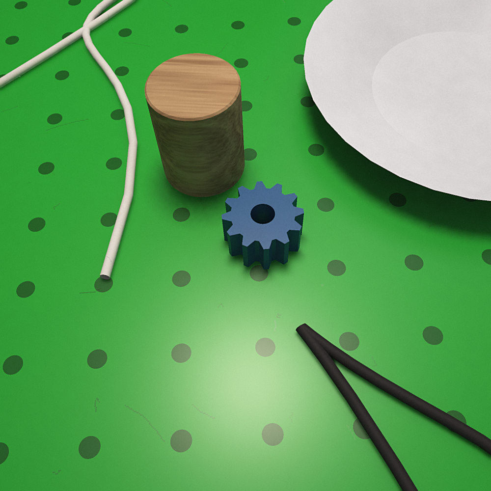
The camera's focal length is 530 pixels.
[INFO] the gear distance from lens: 8.6in
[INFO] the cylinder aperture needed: 1.5in
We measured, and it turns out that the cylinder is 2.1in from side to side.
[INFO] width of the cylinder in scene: 2.1in
